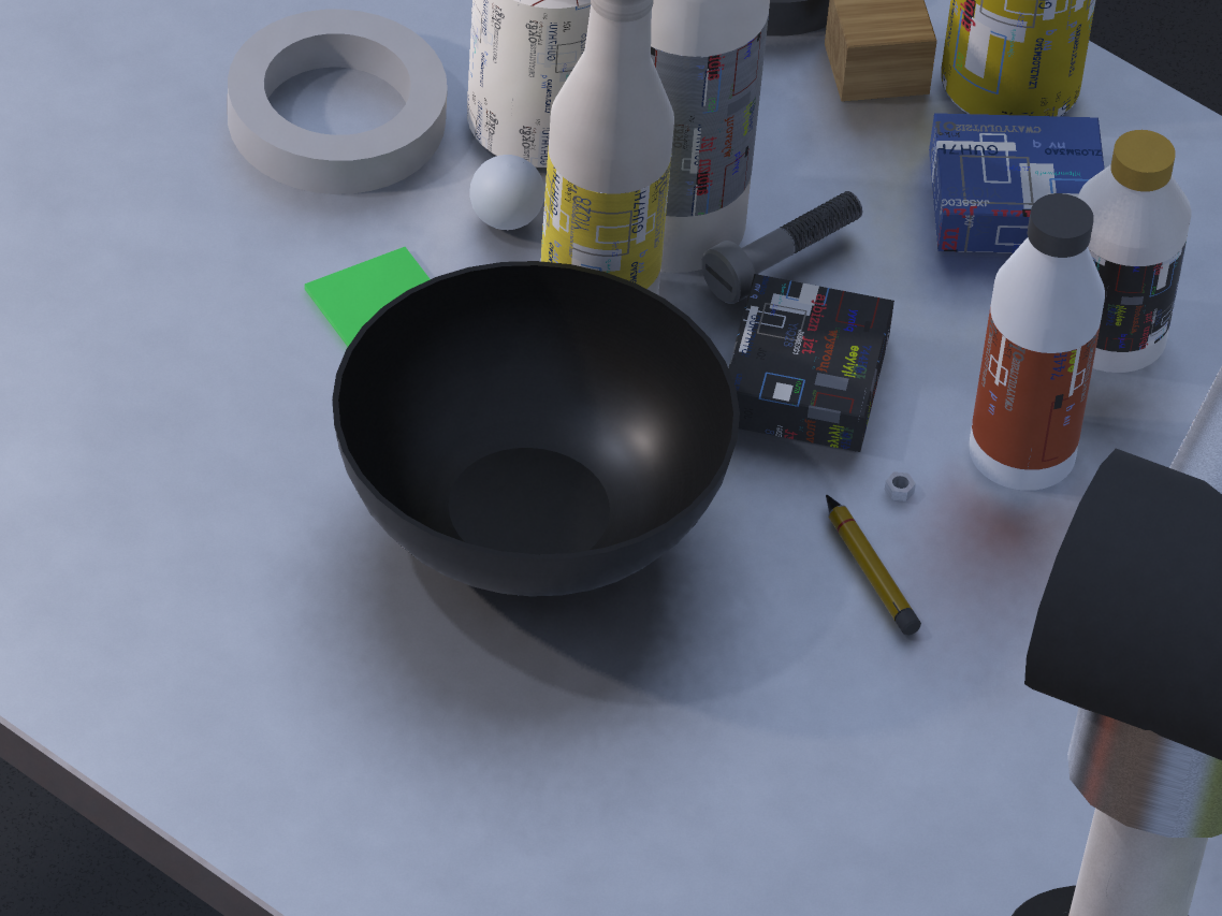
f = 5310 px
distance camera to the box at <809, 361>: 262cm.
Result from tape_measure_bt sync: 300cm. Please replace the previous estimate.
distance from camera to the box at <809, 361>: 300cm.
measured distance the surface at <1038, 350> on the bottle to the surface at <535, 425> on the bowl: 29cm.
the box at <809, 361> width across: 8cm.
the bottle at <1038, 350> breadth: 6cm.
